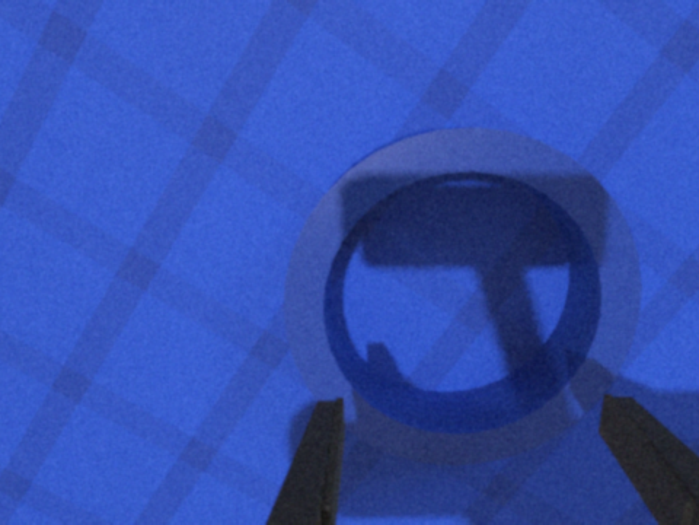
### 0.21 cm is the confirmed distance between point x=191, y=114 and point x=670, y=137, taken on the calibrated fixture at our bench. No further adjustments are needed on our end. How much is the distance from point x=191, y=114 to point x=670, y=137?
I think there's been a mix-up: it looks like 14.1 cm, not 0.21 cm.

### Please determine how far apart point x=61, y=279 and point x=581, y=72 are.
About 17 cm.

